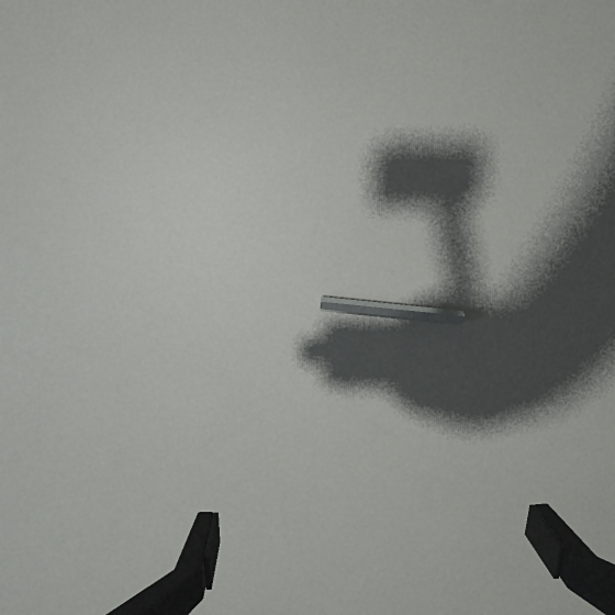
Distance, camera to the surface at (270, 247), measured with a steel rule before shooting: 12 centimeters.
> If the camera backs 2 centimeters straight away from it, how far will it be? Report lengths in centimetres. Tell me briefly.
That comes to 14 centimeters.
